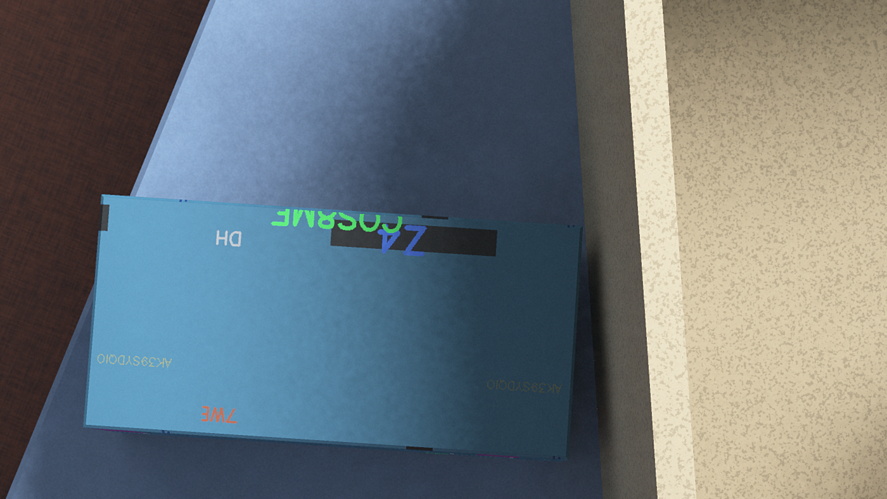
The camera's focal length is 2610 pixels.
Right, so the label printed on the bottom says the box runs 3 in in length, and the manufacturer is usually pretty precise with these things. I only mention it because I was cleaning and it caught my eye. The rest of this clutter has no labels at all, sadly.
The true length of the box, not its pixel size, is 3 in.
